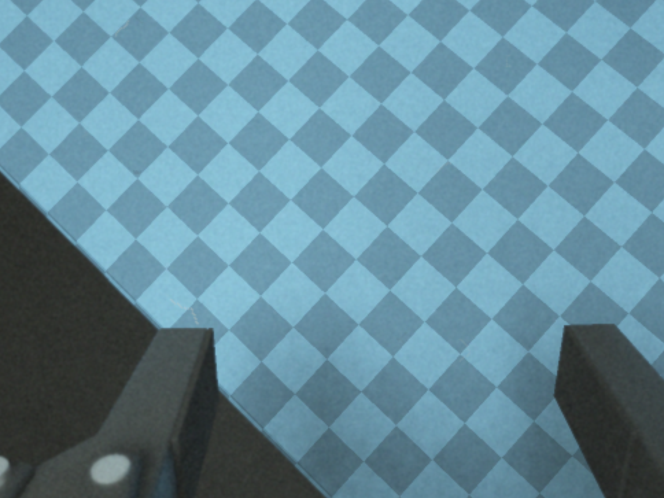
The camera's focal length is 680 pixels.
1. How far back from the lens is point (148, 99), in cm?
23.1 centimetres
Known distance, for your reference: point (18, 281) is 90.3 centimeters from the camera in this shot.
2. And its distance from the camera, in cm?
90.3 centimetres
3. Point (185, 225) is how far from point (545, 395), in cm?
12.4 centimetres
